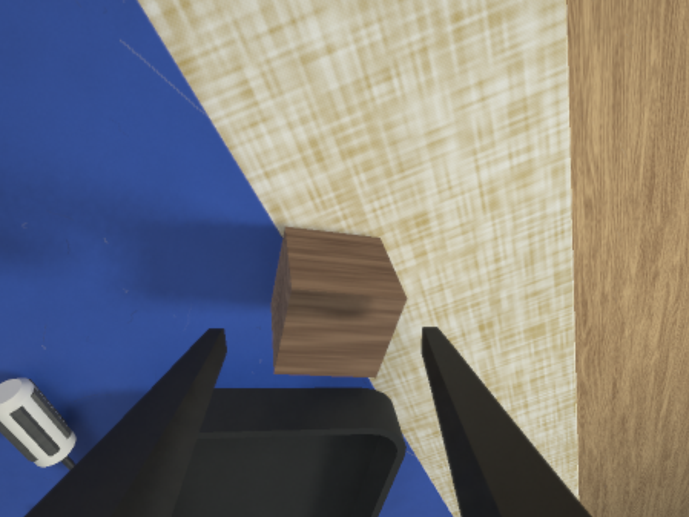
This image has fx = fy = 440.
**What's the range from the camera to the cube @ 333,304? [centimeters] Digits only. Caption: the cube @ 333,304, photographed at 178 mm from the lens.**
17.8

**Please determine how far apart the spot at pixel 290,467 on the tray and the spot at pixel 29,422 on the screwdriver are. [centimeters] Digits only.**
17.1

